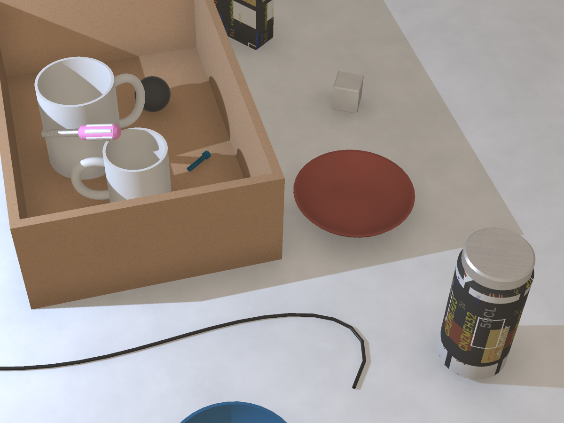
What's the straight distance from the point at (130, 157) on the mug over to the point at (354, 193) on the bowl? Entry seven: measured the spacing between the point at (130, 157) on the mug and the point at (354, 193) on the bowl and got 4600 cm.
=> It looks closer to 24.9 cm, so I'd double-check that 4600 cm.
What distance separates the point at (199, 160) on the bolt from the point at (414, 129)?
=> 26.3 cm
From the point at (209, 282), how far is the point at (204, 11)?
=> 34.3 cm
